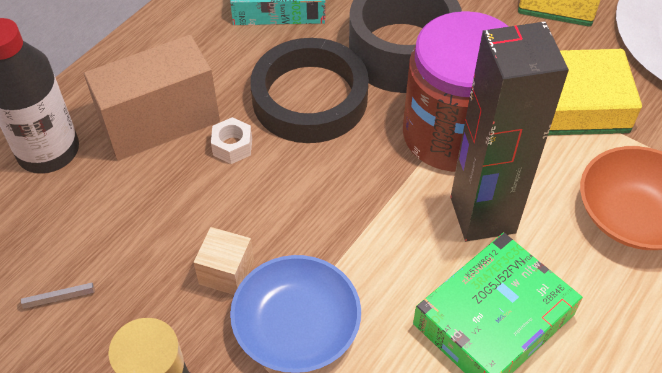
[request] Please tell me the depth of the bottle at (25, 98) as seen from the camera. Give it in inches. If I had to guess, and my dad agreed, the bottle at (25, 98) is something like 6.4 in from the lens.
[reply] 25.1 in
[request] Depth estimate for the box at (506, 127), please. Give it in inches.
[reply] 22 in
